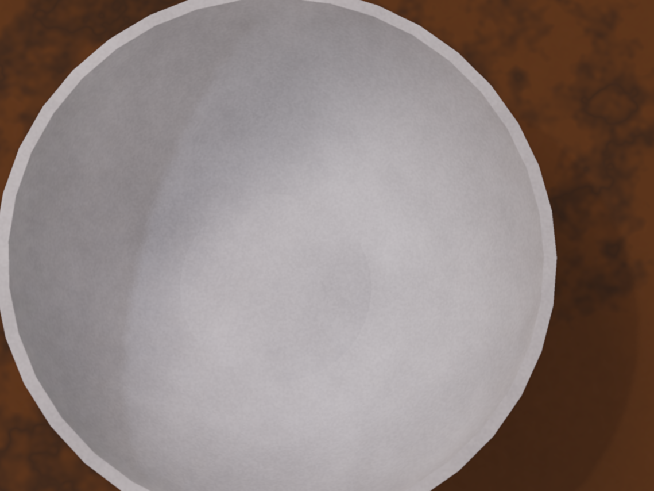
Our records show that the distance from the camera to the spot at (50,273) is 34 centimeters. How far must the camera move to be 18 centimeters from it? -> 16 centimeters.
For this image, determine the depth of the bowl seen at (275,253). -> 36.9 centimeters.
